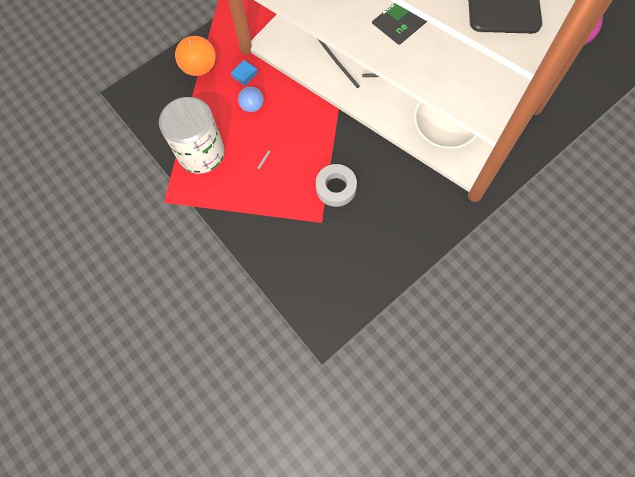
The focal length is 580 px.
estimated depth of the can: 794 millimetres
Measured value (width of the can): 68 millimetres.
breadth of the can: 68 millimetres
